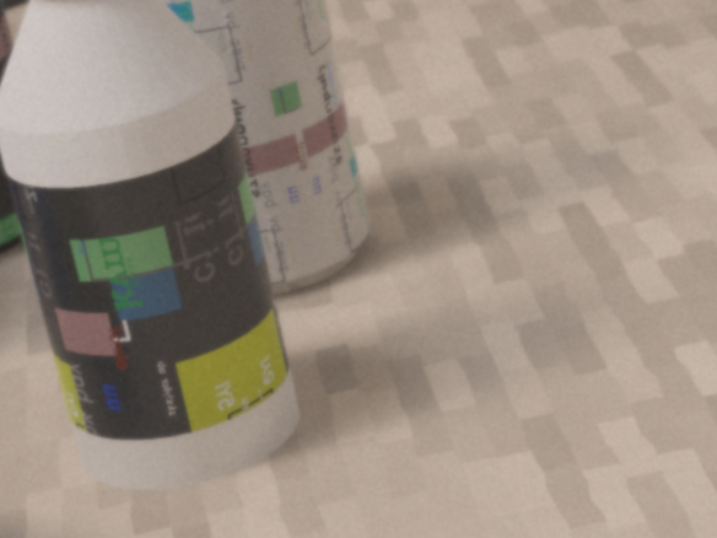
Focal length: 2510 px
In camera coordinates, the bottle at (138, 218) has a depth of 64 centimetres.
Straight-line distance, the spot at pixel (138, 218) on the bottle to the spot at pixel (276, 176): 12.2 centimetres.
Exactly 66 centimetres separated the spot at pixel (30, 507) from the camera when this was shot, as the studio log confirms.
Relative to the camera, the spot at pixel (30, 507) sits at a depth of 66 centimetres.
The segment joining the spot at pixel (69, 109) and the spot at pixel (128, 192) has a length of 2.5 centimetres.
